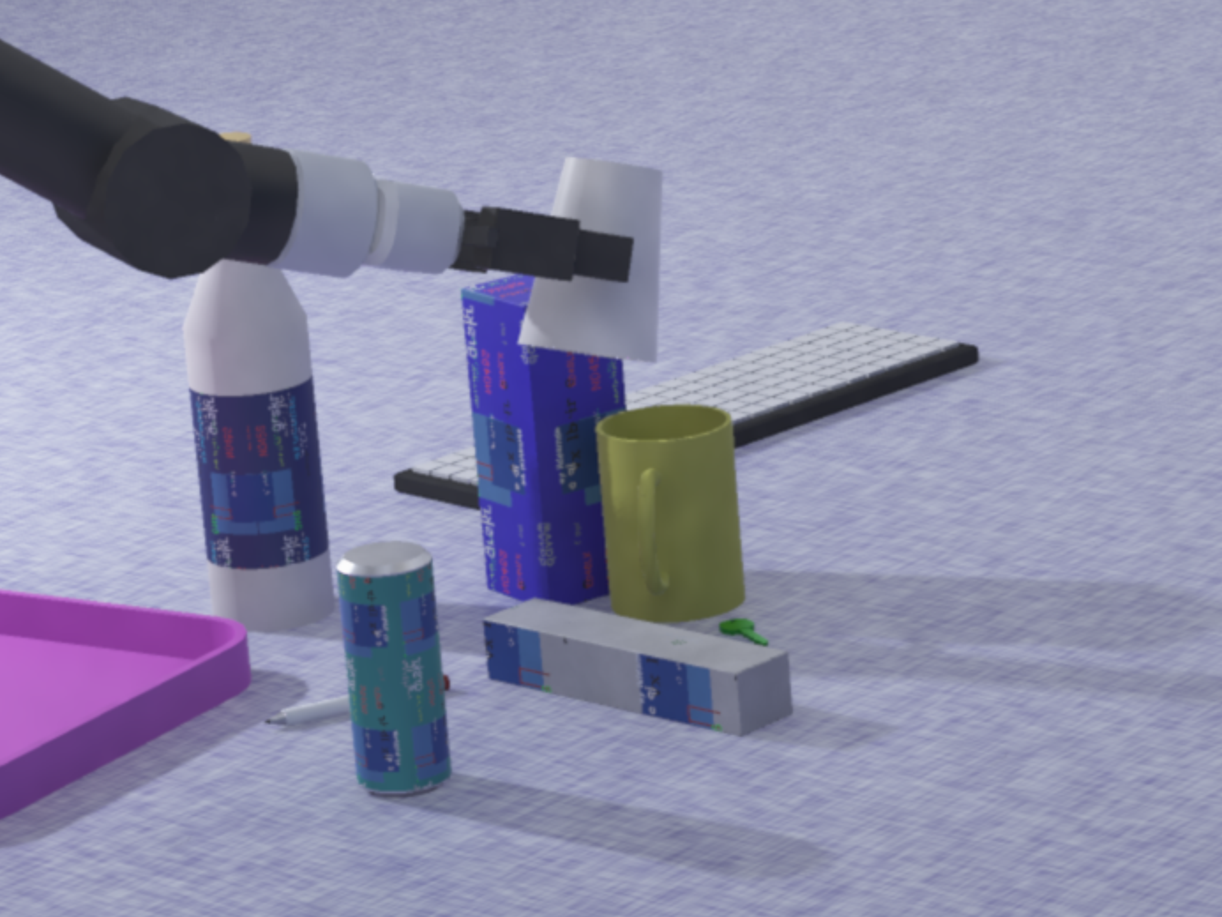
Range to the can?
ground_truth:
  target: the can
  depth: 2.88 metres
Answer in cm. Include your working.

Distance = 288.0 cm, as given
So the depth is 288.0 cm.
